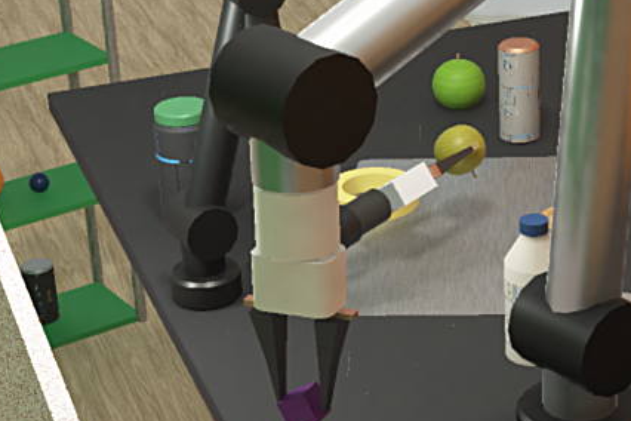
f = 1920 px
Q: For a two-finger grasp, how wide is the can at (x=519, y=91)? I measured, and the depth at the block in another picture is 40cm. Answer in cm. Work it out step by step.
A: Depth ~ 251.9 cm
Opposite edges: (500, 91), (539, 90)
Apparent size = sqrt((539 - 500)**2 + (91 - 90)**2) = 39 px
Actual size = depth * apparent size / focal length = 251.9 * 39 / 1920 = 5.1 cm
